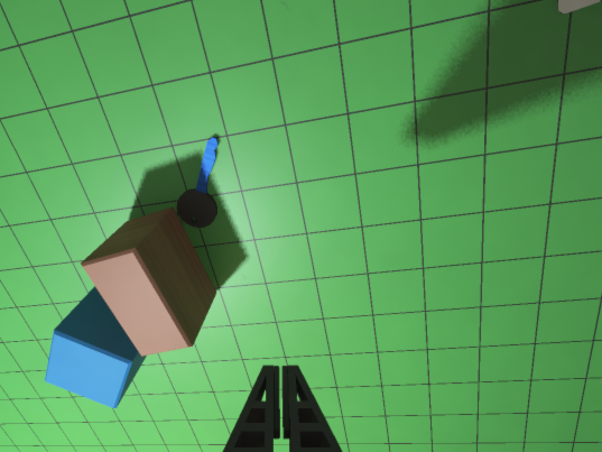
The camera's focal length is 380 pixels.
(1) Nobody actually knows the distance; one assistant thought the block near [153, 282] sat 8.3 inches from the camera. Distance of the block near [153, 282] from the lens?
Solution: 7.1 inches
